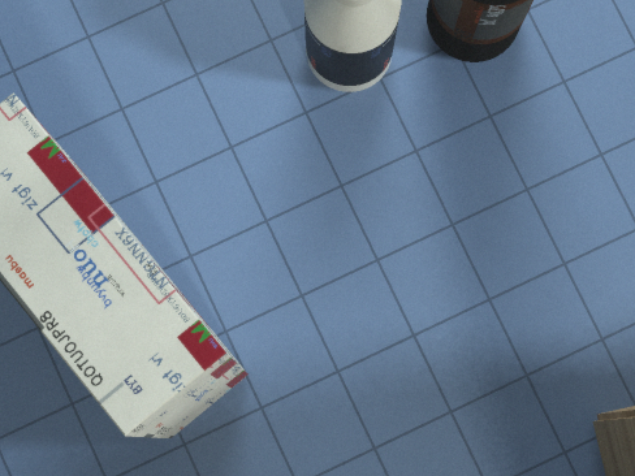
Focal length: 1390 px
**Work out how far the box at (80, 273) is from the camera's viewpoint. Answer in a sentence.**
The depth of the box at (80, 273) is 66.3 cm.

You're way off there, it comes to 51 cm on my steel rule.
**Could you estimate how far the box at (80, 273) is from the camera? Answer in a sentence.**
Relative to the camera, the box at (80, 273) sits at a depth of 51 cm.

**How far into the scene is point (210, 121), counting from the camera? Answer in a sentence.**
The scene depth at point (210, 121) is 67.7 cm.

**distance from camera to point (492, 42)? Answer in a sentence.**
The distance from the camera to point (492, 42) is 64.9 cm.

